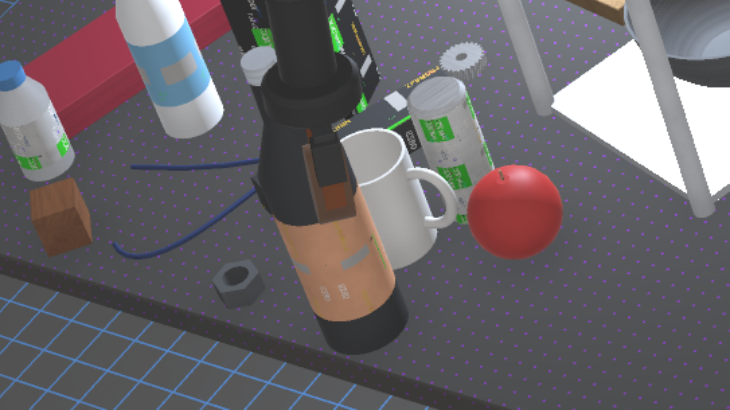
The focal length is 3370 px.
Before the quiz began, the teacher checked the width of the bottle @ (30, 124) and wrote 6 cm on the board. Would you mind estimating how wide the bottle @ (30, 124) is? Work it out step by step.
True size ≈ 6.0 cm (your figure)
Answer: 6.0 cm
